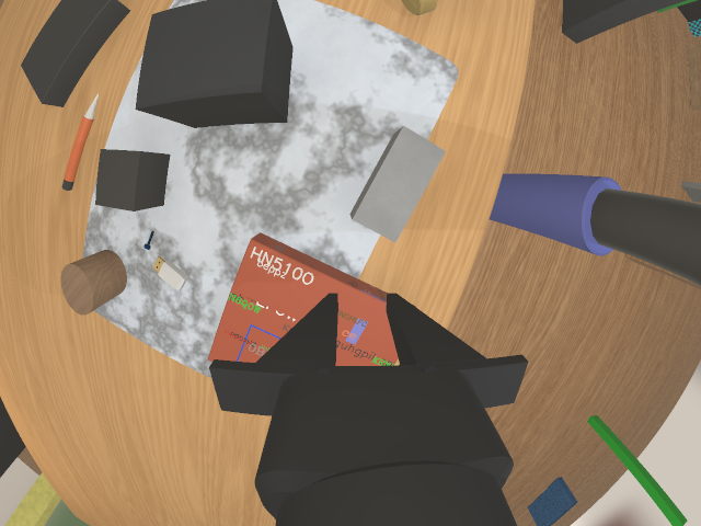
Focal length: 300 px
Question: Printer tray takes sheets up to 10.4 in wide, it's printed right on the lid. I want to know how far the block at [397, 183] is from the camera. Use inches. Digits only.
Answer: 8.2

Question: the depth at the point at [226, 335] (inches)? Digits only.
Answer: 9.6

